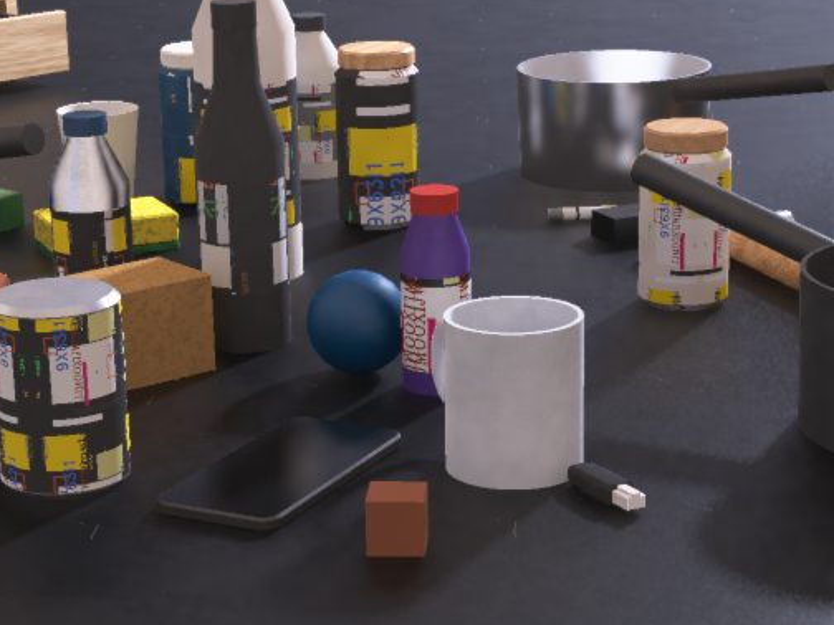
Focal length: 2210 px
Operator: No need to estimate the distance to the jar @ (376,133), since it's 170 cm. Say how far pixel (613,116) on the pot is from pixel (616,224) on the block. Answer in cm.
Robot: 18.3
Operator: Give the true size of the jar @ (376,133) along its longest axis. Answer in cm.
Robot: 14.4
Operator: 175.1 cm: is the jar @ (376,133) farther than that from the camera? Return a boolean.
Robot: False
